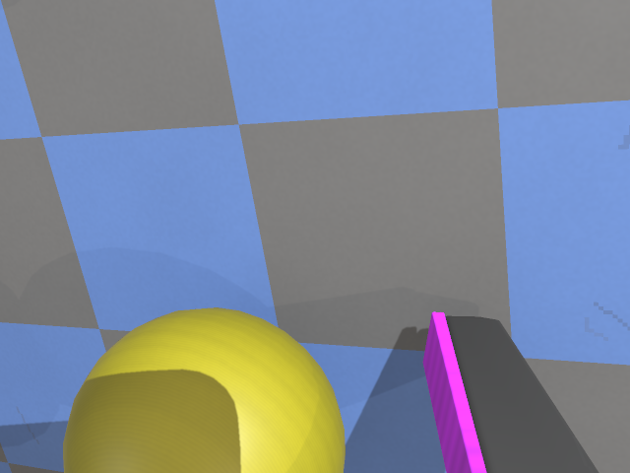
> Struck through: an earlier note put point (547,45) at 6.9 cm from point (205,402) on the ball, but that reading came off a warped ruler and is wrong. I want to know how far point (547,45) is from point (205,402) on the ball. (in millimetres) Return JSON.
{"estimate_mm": 58}
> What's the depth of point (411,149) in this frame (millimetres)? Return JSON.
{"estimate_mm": 99}
